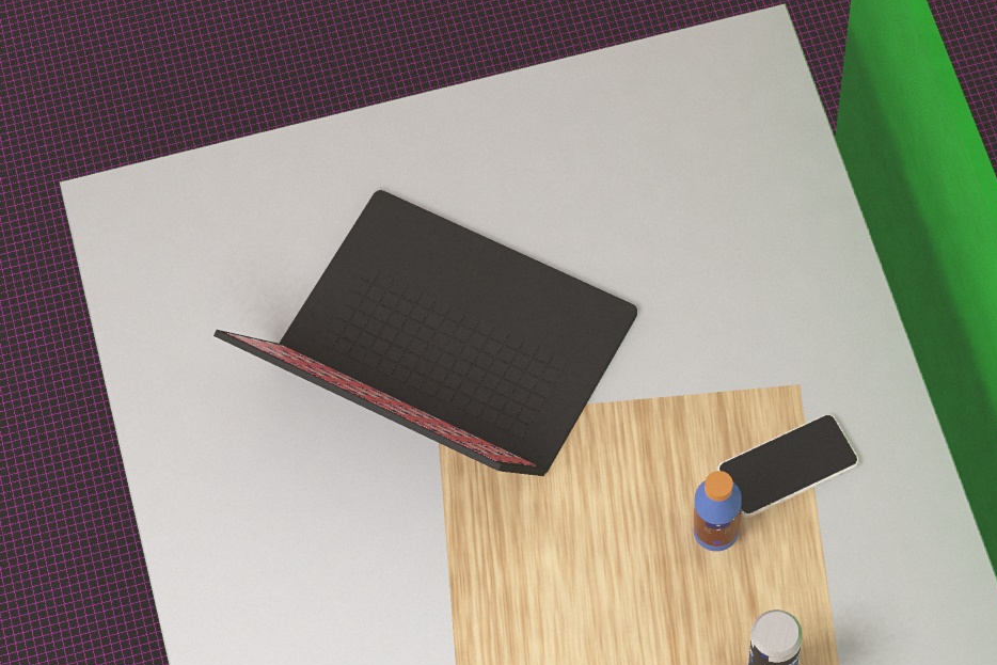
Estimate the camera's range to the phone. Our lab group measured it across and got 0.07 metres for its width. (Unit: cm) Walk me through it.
Actual size ≈ 7.0 cm (your figure)
Endpoints: (775, 437), (801, 493)
Size in the image = √((801 - 775)² + (493 - 437)²) = 62 px
Focal length ≈ 2910 px
Distance = focal length × actual size / size in the image = 2910 × 7.0 / 62 = 328.5 cm
